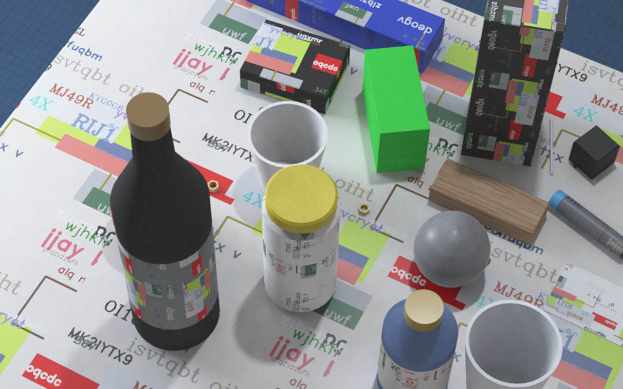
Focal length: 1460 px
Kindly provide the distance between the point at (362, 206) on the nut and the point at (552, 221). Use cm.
about 17.2 cm
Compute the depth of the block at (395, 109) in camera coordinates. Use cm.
about 130.9 cm
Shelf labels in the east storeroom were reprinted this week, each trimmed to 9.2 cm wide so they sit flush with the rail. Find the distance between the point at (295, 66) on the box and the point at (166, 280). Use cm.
about 31.6 cm
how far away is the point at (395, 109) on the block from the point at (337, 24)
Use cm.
about 14.7 cm
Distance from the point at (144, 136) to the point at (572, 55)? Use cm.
about 55.9 cm
